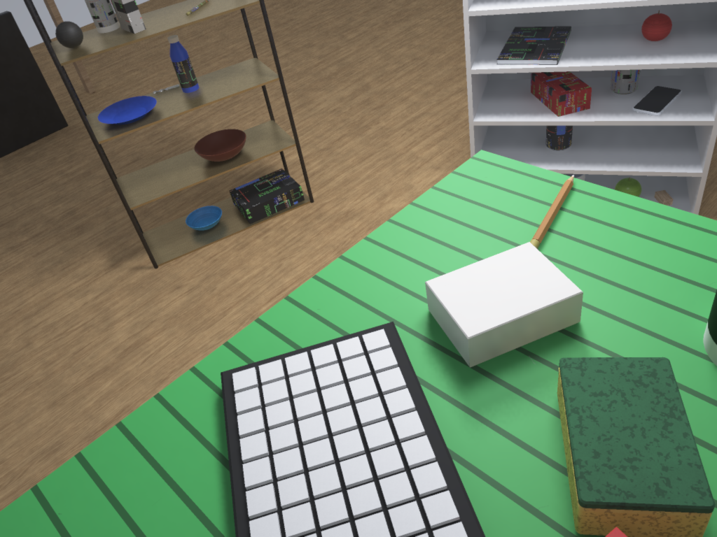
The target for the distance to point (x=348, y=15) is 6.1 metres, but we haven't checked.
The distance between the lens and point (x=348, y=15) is 3.598 metres.
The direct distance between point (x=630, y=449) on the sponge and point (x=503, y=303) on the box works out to 0.131 metres.
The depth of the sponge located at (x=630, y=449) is 0.323 metres.
